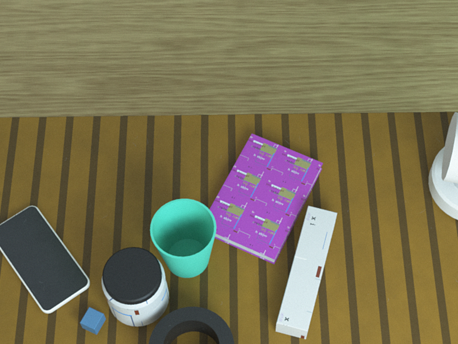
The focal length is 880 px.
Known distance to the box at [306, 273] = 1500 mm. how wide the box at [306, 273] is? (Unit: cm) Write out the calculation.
Distance from the camera: about 150.0 cm, as given
Edges: (291, 268), (321, 276)
Size in the image = sqrt((321 - 291)^2 + (276 - 268)^2) = 31 px
True size = distance from the camera * size in the image / focal length = 150.0 * 31 / 880 = 5.3 cm
